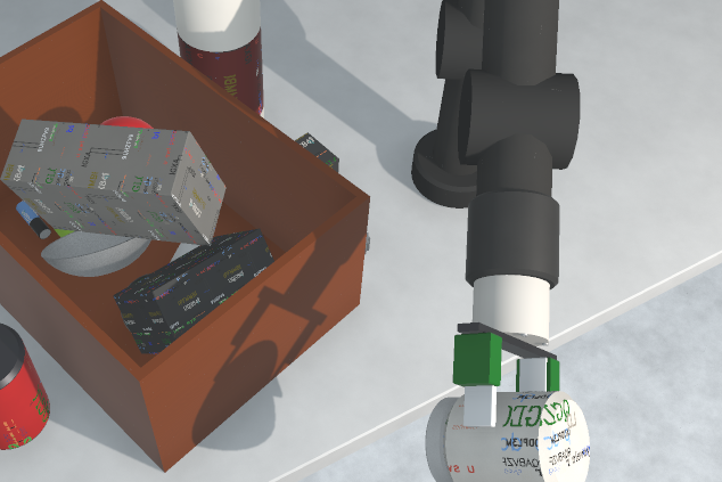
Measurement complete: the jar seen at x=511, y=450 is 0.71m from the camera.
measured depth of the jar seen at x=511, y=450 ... 0.71m
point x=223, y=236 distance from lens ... 1m
